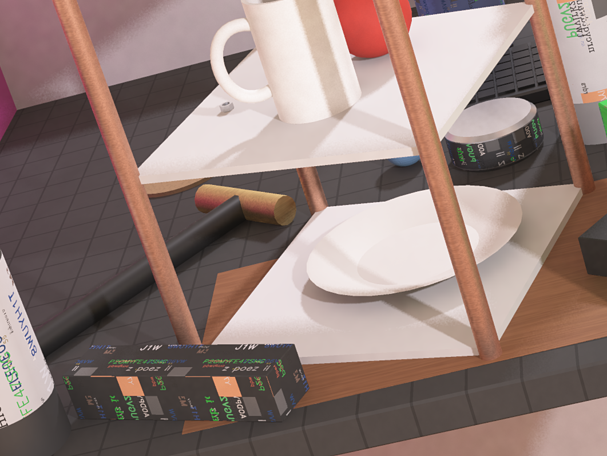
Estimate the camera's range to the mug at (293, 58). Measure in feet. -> ~4.9 feet
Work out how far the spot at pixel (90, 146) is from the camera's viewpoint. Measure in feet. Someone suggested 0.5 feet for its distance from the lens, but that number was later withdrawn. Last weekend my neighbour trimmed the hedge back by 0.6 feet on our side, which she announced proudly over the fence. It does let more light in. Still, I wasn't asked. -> ~7 feet
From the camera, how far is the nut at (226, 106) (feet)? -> ~5.2 feet
